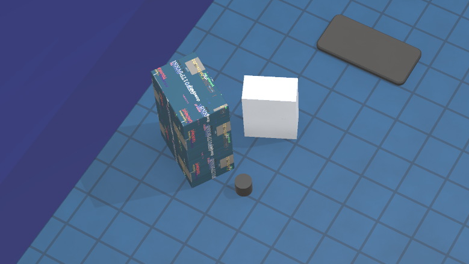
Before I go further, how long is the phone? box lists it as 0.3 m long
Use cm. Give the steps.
Real span: about 30.0 cm (given)
There's nothing to calculate: the length is 30.0 cm.
